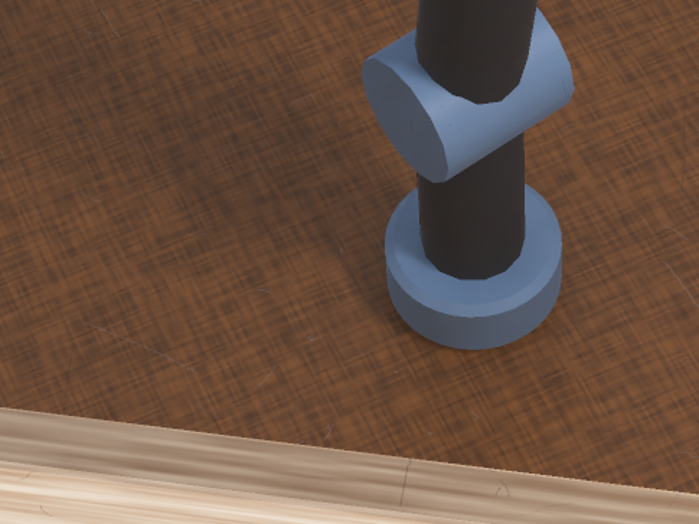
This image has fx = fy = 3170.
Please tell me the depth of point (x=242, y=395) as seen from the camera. Roughly 1.4 meters
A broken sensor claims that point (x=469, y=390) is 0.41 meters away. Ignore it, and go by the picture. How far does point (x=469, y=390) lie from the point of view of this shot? Roughly 1.39 meters
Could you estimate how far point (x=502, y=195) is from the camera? Roughly 1.33 meters
